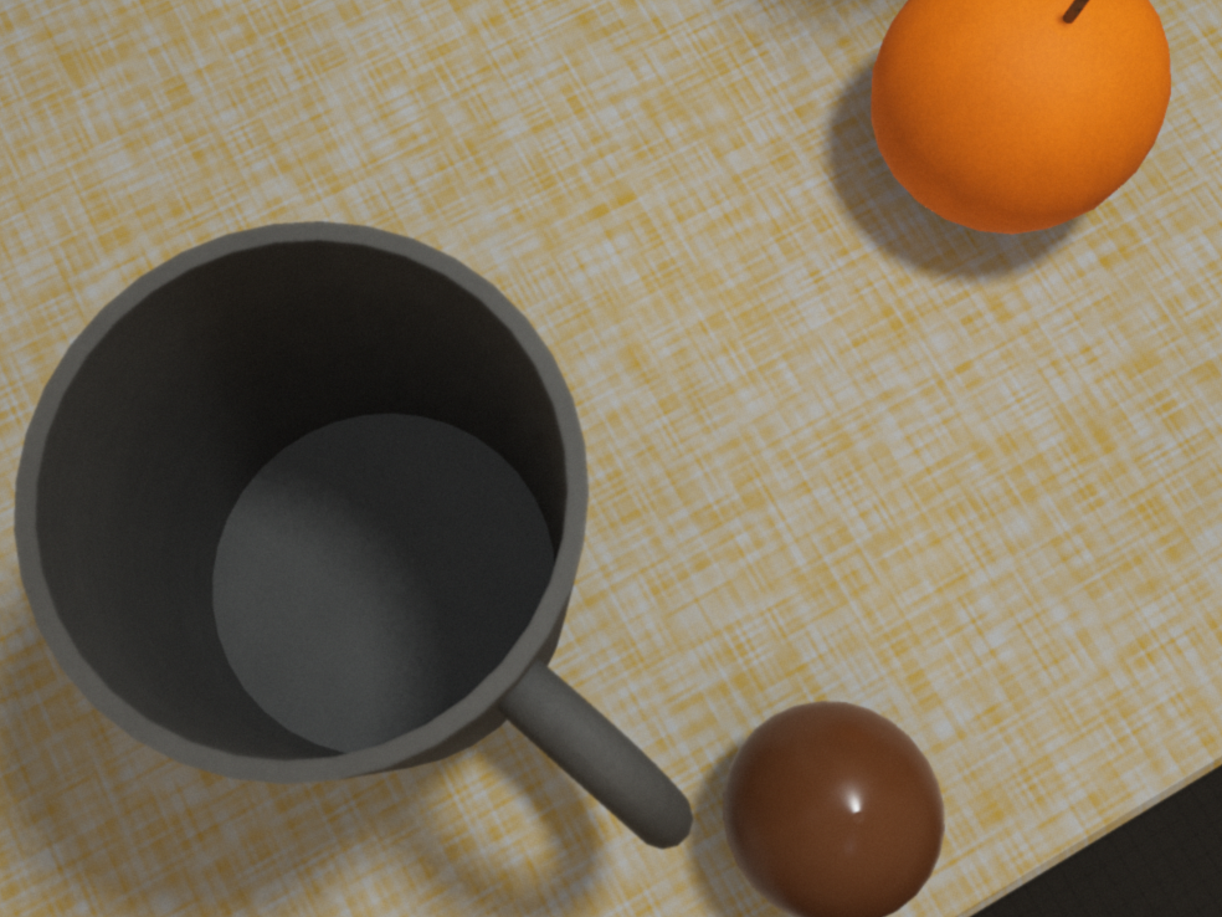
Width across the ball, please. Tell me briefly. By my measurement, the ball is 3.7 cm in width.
According to the information above, 3.7 cm.

